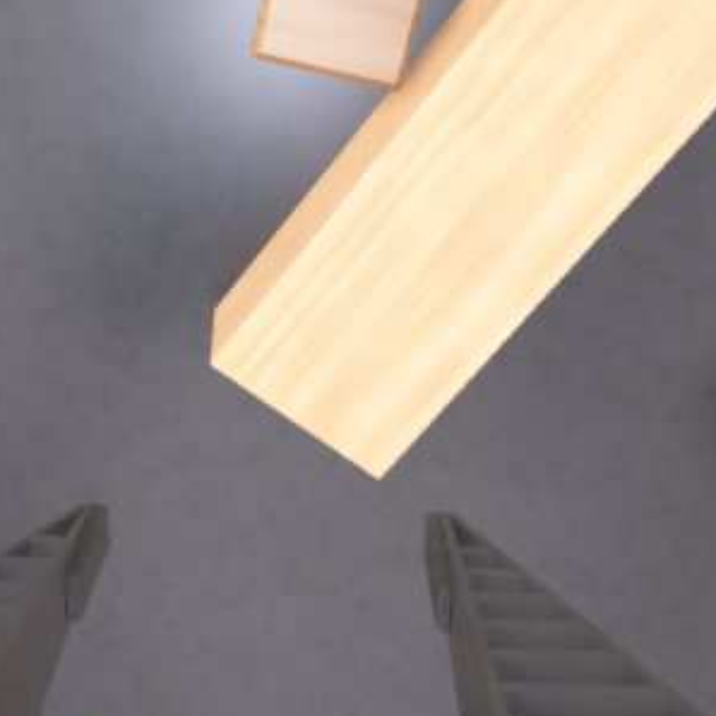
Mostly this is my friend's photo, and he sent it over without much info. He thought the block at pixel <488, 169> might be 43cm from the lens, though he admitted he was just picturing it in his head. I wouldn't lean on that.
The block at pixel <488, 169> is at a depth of 18cm.
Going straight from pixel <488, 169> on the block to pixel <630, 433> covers 9cm.
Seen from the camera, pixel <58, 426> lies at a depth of 22cm.
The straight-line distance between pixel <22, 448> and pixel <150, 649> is 7cm.
